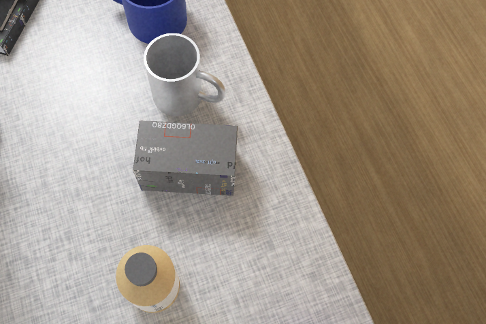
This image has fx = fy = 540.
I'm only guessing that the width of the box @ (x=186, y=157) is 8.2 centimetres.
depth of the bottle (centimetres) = 51.5
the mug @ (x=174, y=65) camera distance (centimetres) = 72.2
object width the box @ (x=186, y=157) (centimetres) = 11.4
